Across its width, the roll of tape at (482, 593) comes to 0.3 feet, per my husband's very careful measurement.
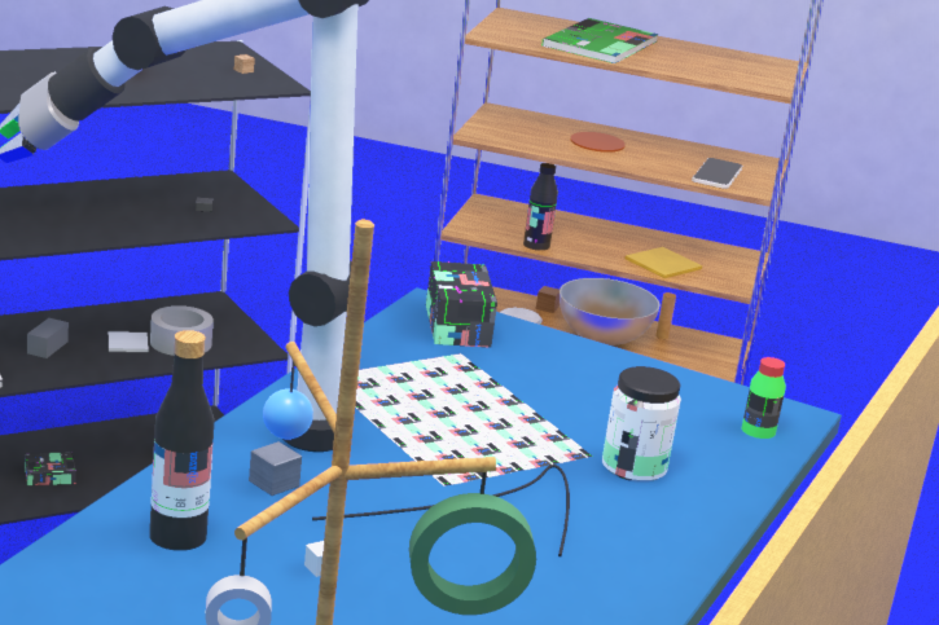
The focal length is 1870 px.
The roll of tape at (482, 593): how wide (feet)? 0.3 feet
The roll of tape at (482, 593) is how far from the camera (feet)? Approx. 4.5 feet
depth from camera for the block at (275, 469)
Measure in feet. Approx. 5.8 feet
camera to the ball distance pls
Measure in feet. Approx. 4.5 feet
